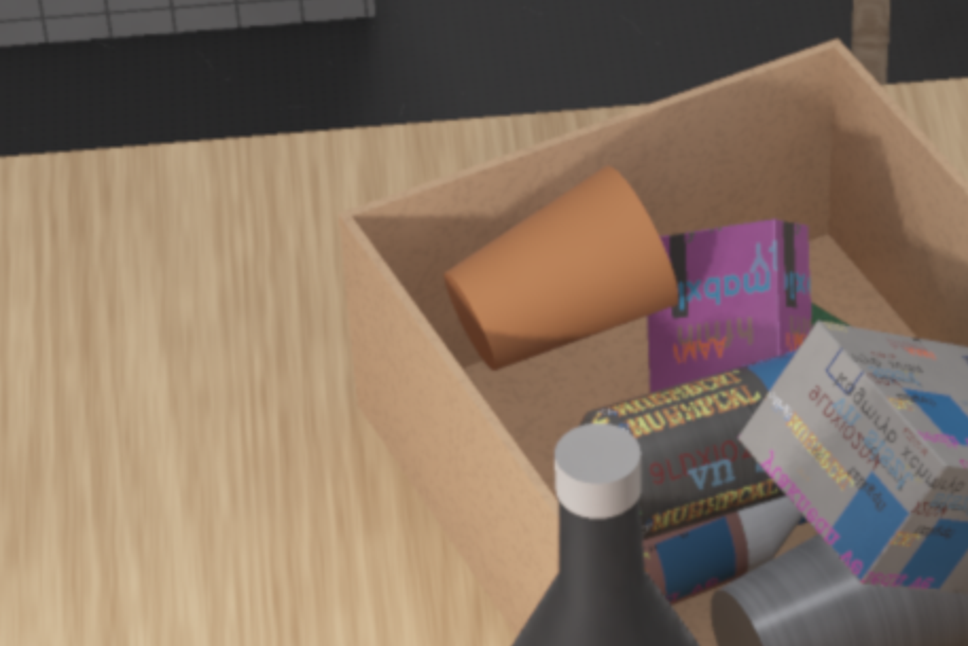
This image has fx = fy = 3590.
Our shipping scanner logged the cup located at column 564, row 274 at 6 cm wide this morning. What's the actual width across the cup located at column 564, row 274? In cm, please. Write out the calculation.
Actual size = 6.0 cm, as given
So the width is 6.0 cm.
